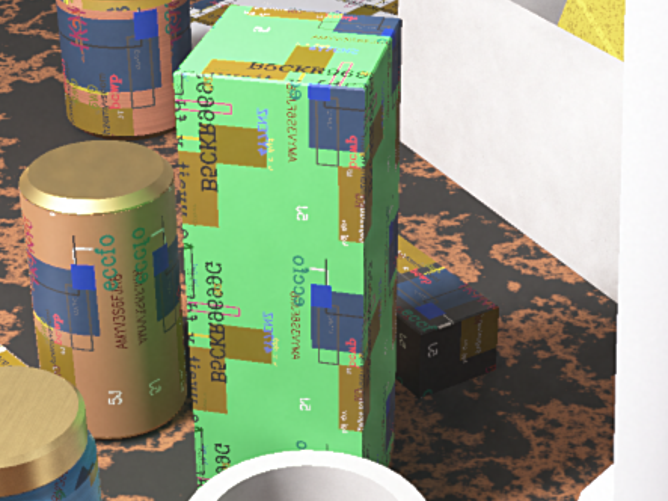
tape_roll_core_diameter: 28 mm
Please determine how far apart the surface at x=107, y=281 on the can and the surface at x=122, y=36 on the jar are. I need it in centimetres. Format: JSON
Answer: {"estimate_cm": 31.6}
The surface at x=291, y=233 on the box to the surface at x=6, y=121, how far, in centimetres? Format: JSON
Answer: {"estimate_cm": 48.1}
